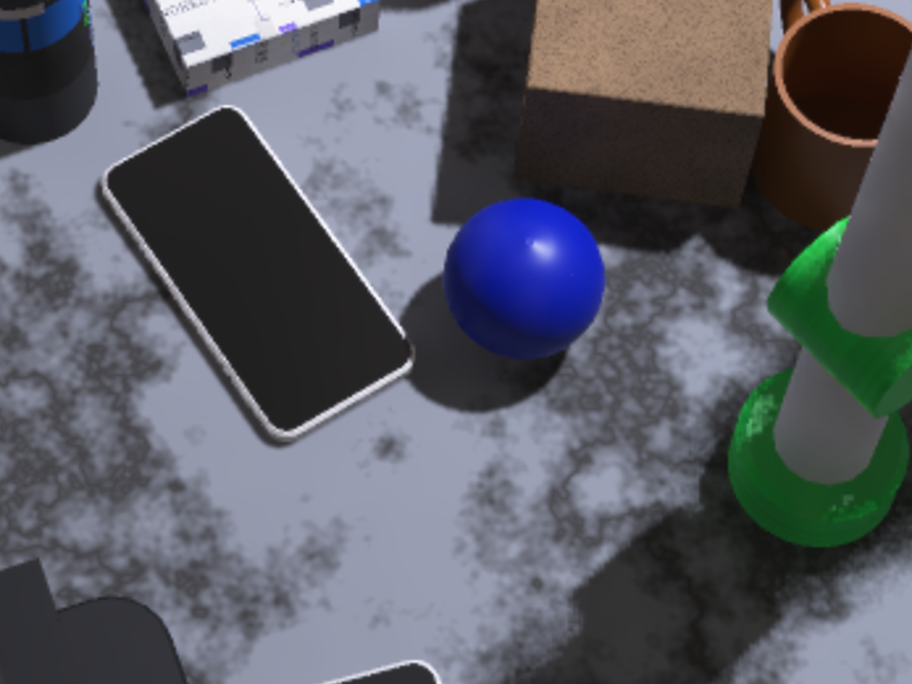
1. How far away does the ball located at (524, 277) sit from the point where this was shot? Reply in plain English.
I'd say 1.23 m.
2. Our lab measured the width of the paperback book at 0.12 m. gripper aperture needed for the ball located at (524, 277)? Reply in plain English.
I'd estimate 0.06 m.
